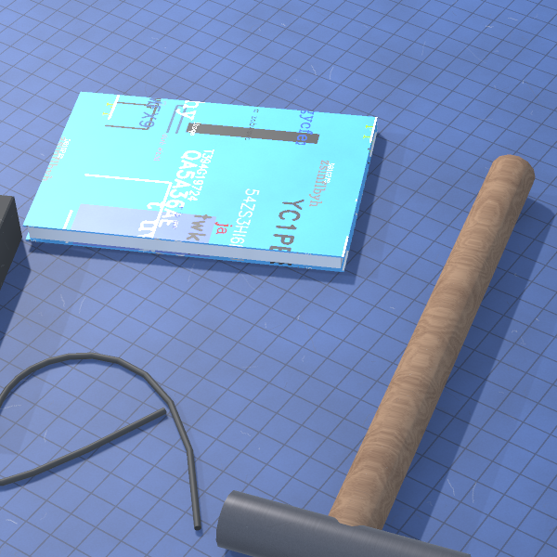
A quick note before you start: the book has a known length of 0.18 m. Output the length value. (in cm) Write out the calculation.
Real span = 18.0 cm (given)
Answer: 18.0 cm
